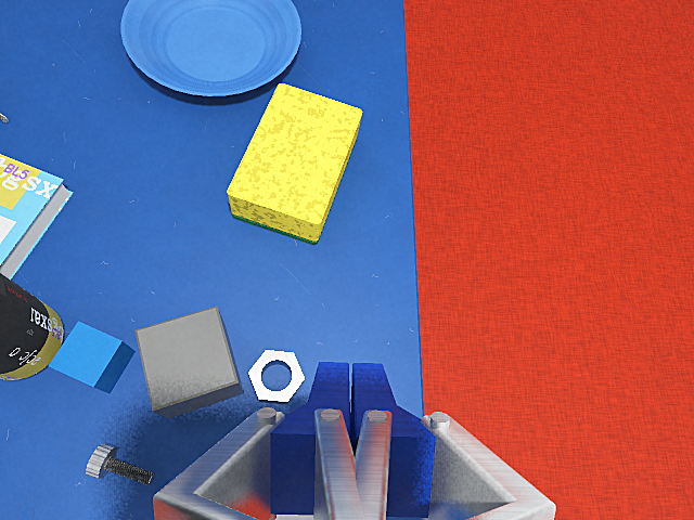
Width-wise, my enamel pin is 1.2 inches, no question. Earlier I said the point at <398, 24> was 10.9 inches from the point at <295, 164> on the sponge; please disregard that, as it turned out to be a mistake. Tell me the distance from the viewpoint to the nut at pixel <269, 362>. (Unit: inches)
13.2 inches
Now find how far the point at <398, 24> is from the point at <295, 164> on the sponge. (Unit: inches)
8.5 inches
